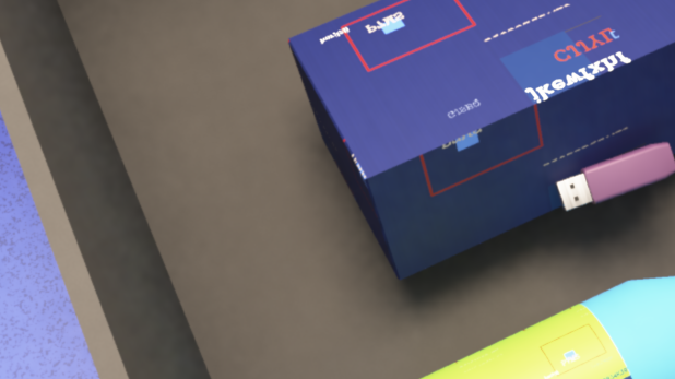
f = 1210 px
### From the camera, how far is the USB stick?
Depth: 49.6 cm.

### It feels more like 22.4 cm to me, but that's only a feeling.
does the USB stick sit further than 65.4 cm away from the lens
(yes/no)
no

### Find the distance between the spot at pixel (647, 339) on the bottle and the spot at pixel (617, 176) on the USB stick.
Approximately 6.9 cm.

